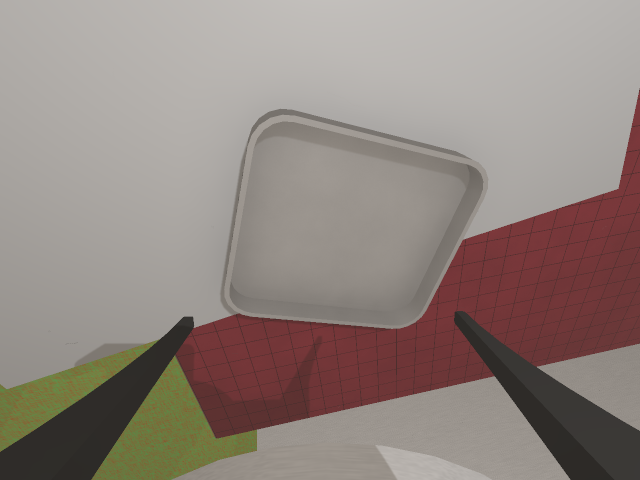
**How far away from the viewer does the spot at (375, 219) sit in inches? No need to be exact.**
around 10 inches

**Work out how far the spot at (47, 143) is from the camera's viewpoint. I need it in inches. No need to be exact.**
around 8 inches

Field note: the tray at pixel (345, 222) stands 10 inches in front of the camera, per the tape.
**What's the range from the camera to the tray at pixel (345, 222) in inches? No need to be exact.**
10 inches

